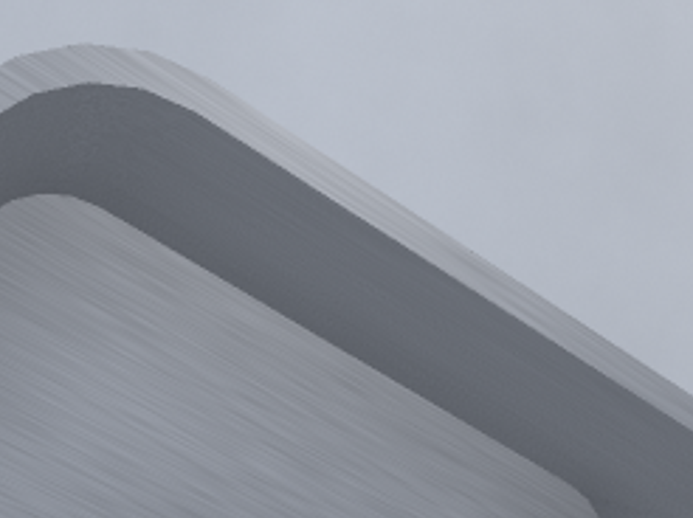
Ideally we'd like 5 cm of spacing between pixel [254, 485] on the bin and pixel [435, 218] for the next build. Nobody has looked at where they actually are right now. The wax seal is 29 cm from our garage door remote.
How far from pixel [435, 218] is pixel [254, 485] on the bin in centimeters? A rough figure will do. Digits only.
7
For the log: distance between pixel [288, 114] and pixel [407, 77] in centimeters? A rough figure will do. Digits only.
3
